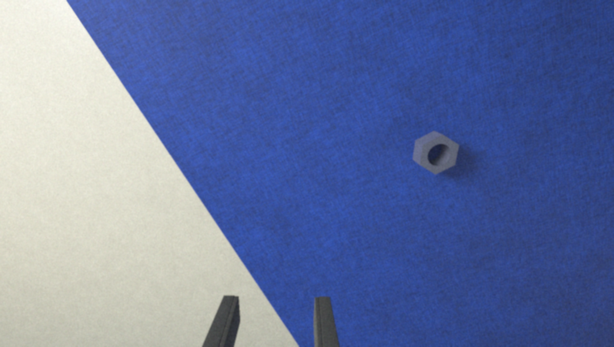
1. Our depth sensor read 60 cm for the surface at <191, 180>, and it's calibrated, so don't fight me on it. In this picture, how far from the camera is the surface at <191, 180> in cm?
60 cm
